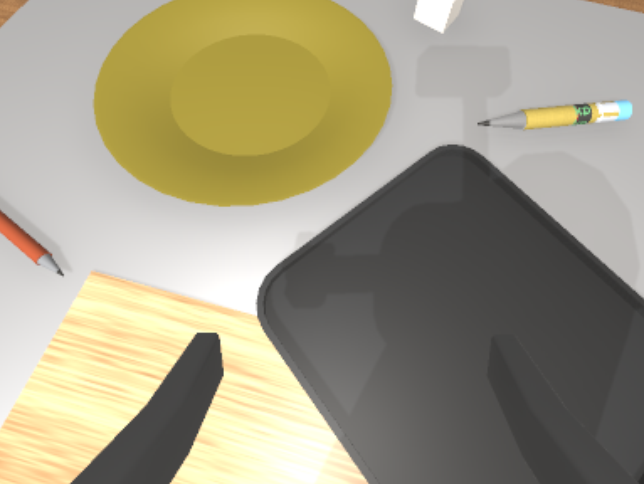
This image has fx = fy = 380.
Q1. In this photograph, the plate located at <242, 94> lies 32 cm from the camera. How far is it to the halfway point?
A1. 16 cm.

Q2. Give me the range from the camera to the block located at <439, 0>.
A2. 32.4 cm.

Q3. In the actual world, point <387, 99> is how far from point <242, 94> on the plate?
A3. 12.4 cm.

